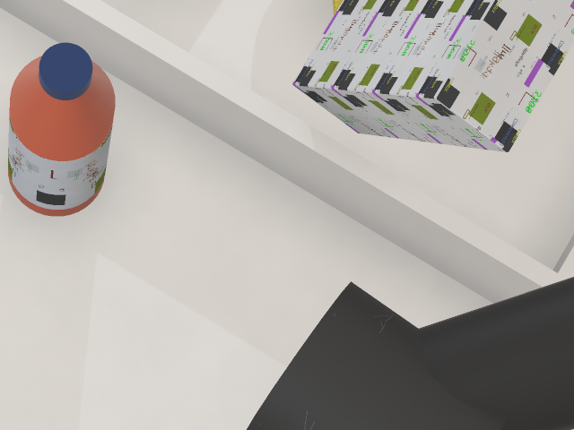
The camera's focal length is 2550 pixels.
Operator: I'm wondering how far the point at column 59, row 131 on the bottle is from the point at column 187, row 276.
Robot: Approximately 18 cm
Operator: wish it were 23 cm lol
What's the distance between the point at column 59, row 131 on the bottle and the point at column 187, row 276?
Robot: Approximately 18 cm
